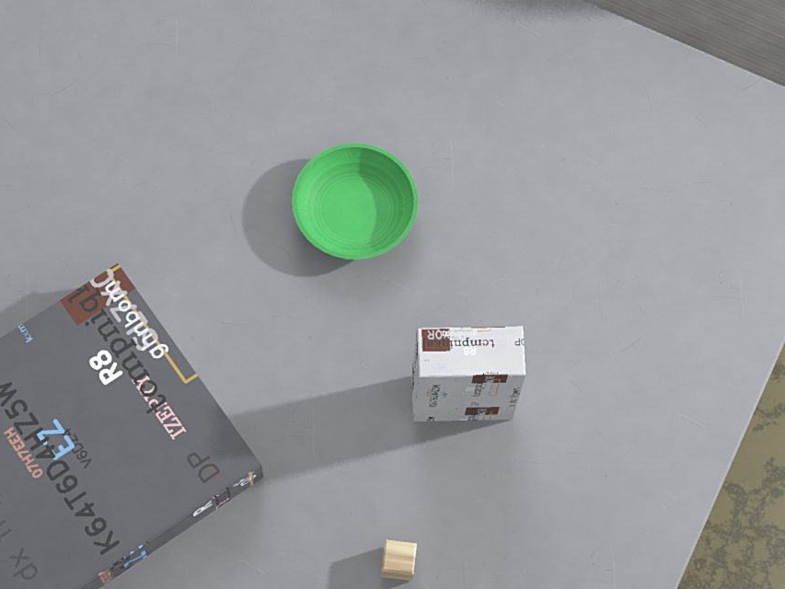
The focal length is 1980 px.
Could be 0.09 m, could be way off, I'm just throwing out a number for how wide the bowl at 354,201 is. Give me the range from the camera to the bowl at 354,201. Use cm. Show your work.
Real size ~ 8.4 cm
Edges: (312, 243), (397, 159)
Apparent size = sqrt((397 - 312)**2 + (243 - 159)**2) = 120 px
Depth = focal length * real size / apparent size = 1980 * 8.4 / 120 = 138.6 cm
